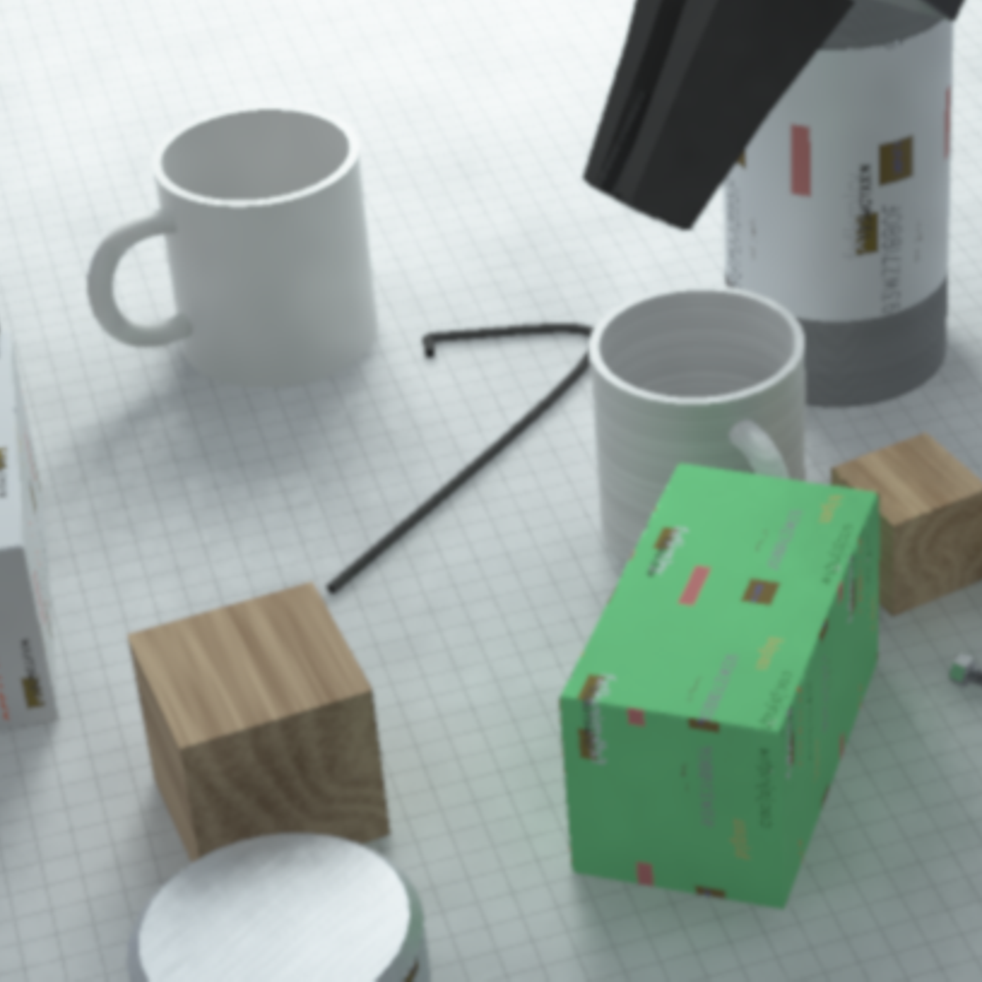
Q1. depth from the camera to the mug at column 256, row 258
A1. 42.8 inches

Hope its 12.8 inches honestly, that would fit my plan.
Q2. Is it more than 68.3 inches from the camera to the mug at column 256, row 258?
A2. no

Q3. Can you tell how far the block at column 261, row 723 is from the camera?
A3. 34.1 inches

